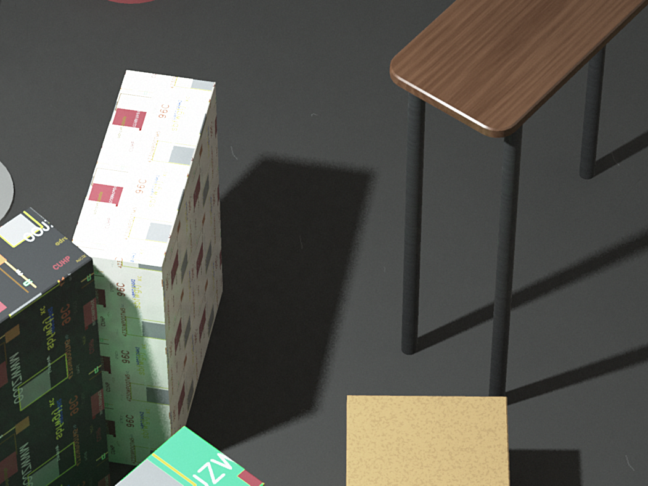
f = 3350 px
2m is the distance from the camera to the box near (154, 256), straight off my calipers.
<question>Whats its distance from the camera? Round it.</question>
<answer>2m</answer>
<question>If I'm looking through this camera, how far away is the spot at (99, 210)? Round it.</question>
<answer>roughly 2m</answer>
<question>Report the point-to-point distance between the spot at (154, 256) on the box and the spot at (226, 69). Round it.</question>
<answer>roughly 0.4m</answer>
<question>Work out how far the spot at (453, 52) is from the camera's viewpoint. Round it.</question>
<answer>roughly 2m</answer>
